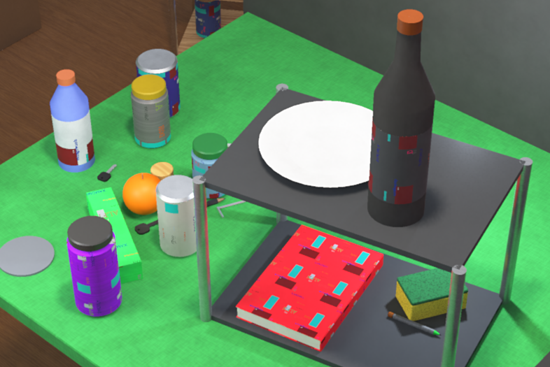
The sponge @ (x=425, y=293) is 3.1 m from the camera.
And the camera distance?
3.1 m
